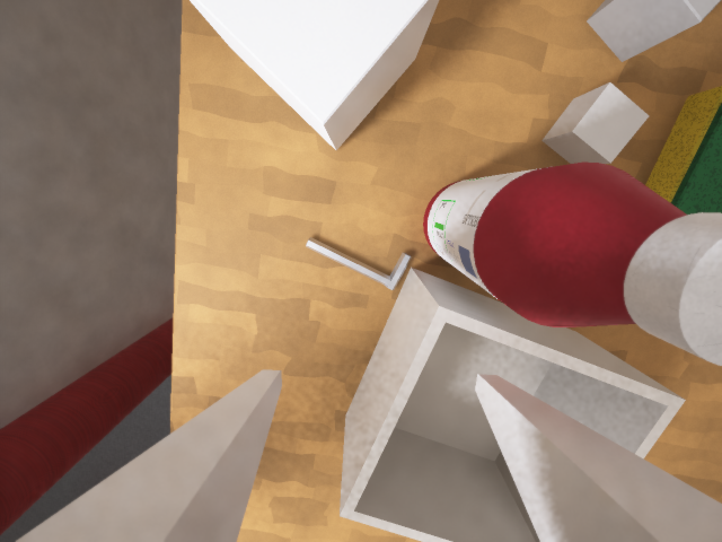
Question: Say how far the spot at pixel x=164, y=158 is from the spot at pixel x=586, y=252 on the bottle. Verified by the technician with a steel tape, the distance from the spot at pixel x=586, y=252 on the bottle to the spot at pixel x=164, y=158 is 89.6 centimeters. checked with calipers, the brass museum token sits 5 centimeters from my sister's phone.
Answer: 89.6 centimeters

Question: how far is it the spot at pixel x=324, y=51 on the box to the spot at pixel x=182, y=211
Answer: 20.9 centimeters

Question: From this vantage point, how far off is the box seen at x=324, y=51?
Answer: 17.6 centimeters

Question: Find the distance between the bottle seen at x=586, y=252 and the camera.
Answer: 11.2 centimeters

